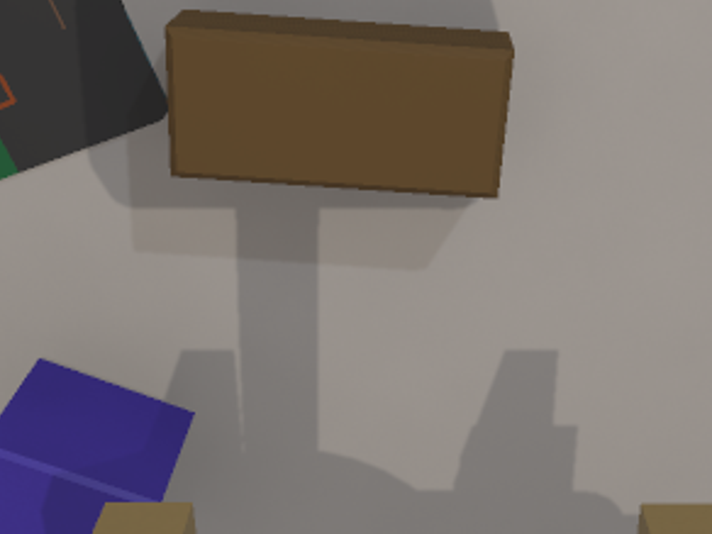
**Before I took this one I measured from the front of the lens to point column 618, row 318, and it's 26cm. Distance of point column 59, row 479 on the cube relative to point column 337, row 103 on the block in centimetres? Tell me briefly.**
It comes to 10.5cm.

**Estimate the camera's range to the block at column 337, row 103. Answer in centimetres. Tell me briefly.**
That's 22cm.

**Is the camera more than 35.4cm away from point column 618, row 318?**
no

